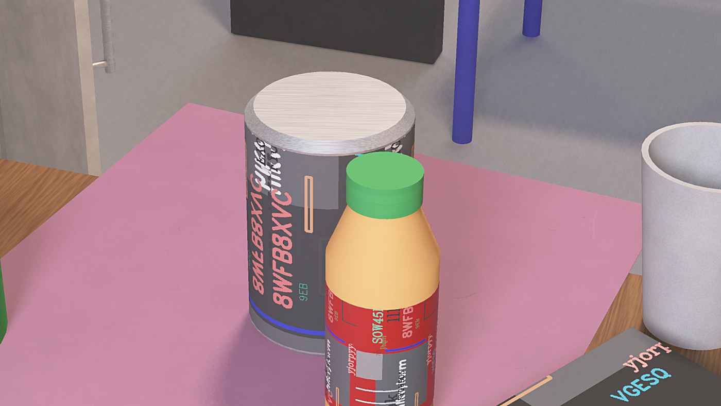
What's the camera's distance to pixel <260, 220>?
681 millimetres
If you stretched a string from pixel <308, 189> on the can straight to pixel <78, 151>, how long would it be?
1015 millimetres
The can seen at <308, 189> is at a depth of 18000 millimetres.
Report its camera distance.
It looks closer to 658 millimetres, so I'd double-check that 18000 millimetres.
